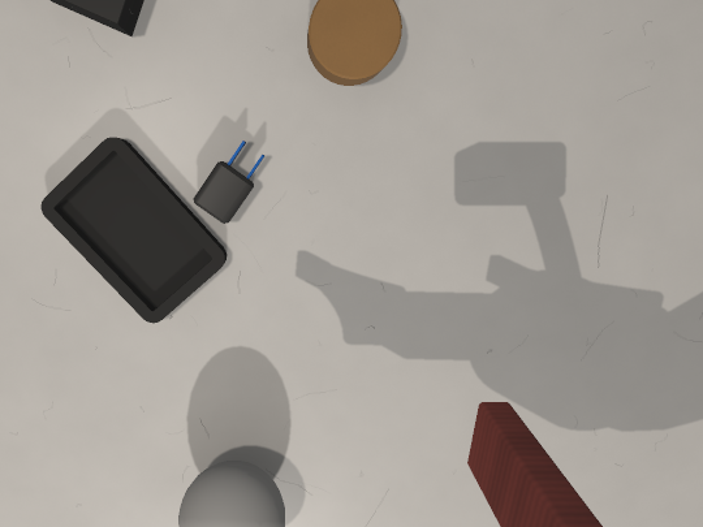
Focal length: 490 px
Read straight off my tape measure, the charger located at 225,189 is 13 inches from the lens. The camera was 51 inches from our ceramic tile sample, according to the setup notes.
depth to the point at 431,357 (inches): 16
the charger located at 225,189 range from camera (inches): 13
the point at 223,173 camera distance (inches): 13
